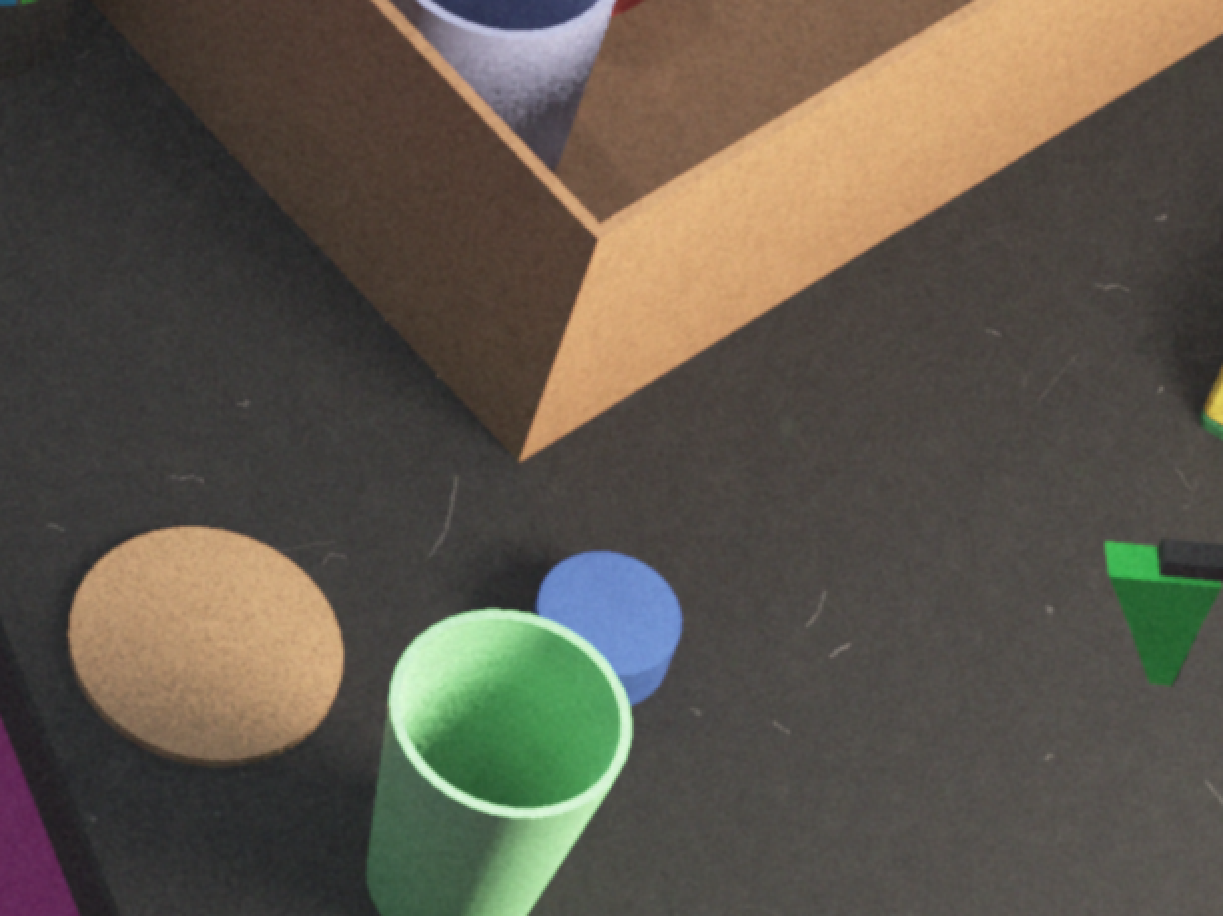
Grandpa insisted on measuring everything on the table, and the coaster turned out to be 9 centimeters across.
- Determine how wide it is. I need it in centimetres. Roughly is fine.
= 9
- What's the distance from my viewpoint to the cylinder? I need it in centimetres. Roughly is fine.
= 279
